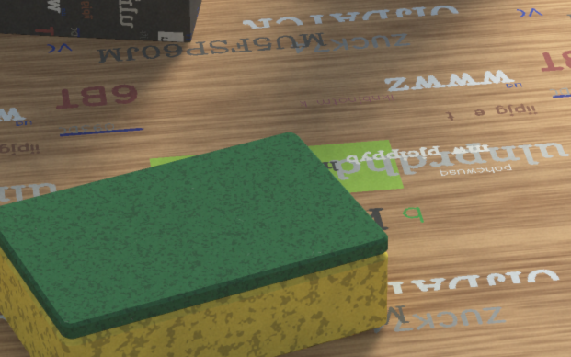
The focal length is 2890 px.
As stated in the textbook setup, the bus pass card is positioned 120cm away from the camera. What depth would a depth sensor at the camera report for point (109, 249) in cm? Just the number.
92
